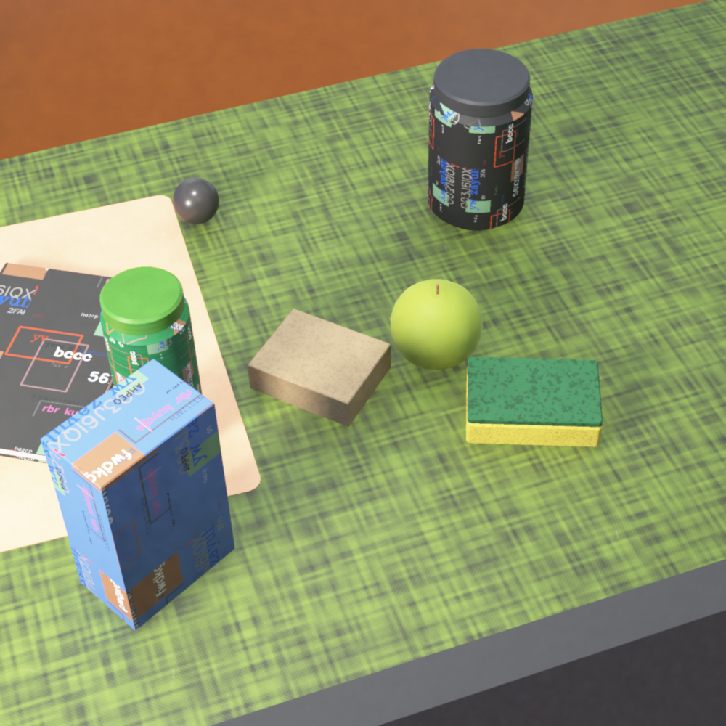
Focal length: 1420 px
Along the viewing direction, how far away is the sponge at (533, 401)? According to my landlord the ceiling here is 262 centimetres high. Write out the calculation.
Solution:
Actual size ~ 9.8 cm
Opposite edges: (466, 399), (600, 403)
Size in the image = sqrt((600 - 466)**2 + (403 - 399)**2) = 134 px
Depth = focal length * actual size / size in the image = 1420 * 9.8 / 134 = 103.9 cm
